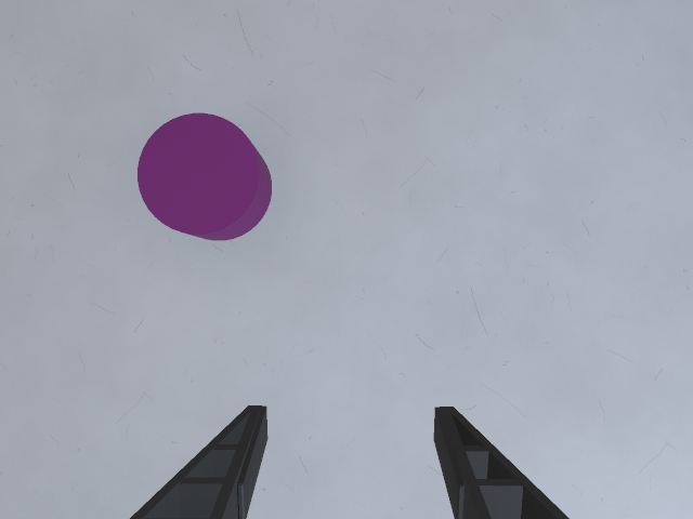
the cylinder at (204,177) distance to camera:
25.9 centimetres
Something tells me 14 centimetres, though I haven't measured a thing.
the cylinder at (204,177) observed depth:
25.9 centimetres
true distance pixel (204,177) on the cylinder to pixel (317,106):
7.8 centimetres
